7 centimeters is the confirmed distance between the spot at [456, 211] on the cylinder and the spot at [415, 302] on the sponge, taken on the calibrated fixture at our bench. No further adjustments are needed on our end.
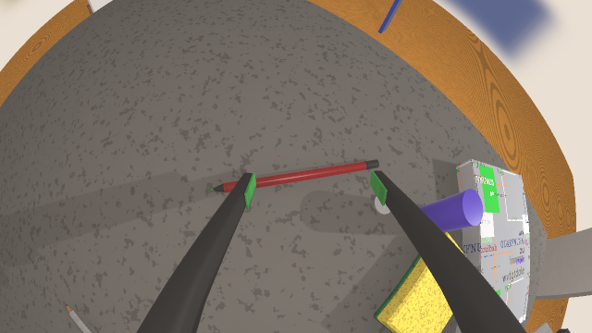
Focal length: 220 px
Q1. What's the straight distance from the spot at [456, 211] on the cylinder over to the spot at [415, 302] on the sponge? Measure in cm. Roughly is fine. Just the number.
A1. 7

